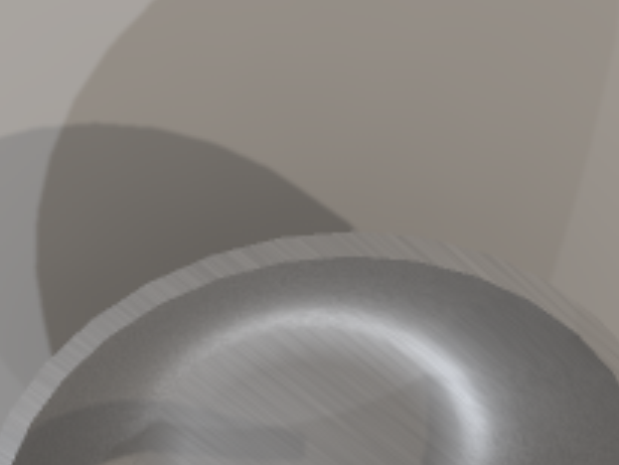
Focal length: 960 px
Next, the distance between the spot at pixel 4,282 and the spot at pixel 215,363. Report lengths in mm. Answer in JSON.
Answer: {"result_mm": 33}
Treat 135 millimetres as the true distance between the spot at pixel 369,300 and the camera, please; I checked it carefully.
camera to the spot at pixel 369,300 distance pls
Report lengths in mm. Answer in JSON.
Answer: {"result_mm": 135}
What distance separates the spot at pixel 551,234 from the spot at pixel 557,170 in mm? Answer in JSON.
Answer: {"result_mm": 9}
